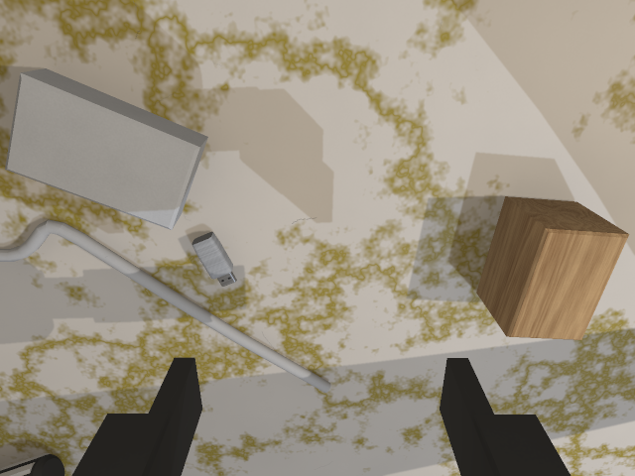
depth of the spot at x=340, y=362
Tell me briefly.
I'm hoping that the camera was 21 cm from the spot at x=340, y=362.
Estimated at 24.6 cm.
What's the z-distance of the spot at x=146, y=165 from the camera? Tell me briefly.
Maybe 17 cm.
